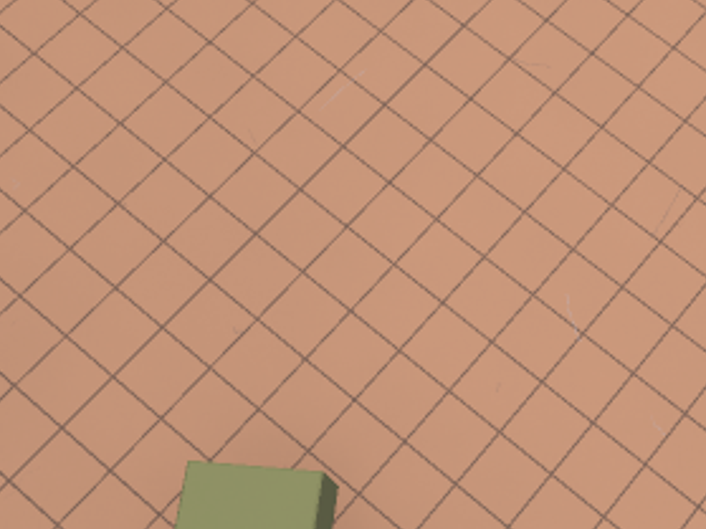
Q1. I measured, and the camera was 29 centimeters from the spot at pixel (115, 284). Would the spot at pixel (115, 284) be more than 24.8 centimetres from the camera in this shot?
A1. Yes

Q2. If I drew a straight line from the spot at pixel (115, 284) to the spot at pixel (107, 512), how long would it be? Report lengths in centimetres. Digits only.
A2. 5.8

